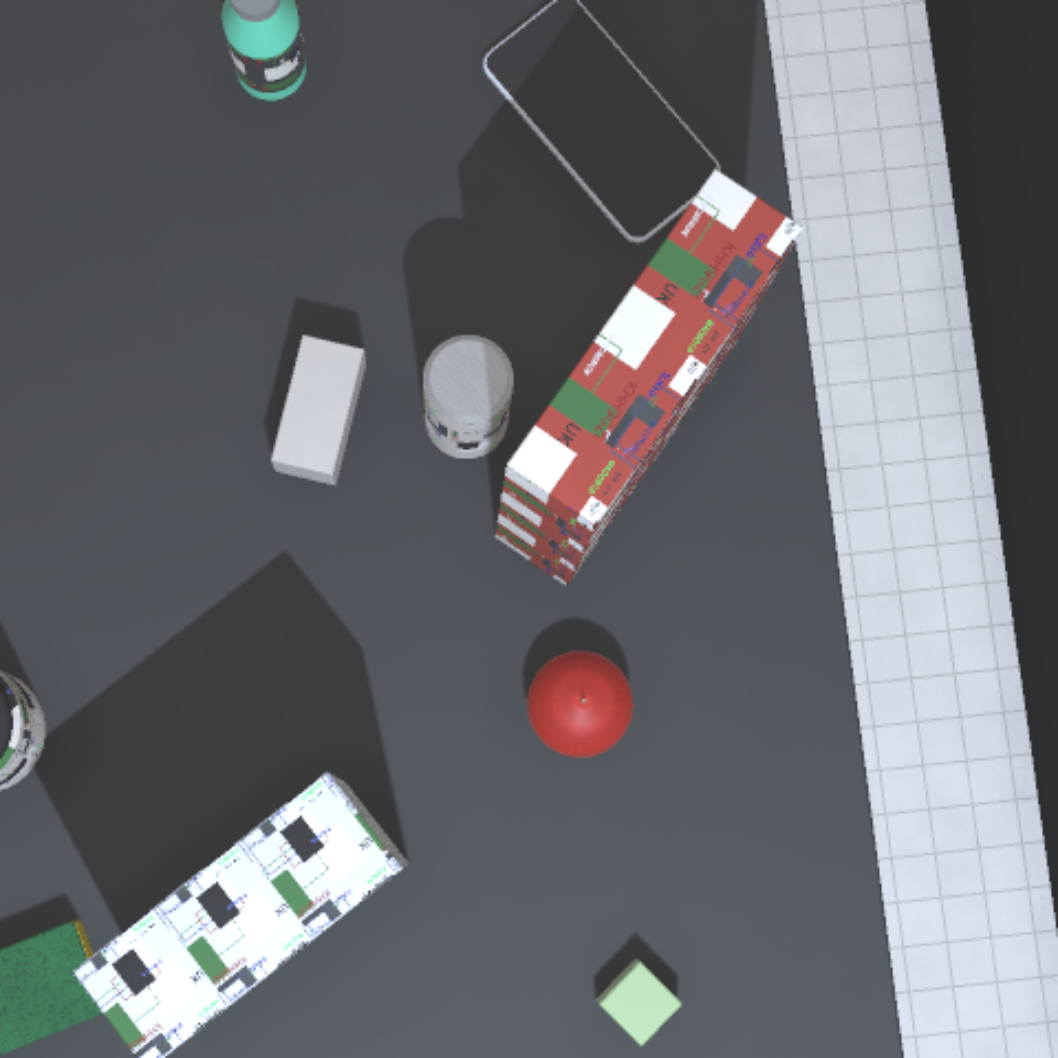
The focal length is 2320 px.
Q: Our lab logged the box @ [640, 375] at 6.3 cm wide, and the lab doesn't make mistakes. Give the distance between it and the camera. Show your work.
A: Actual span ≈ 6.3 cm (as stated)
Opposite edges: (593, 343), (687, 409)
Span in pixels = √((687 − 593)² + (409 − 343)²) = 115 px
Depth = focal length × actual span ÷ span in pixels = 2320 × 6.3 ÷ 115 = 127.1 cm
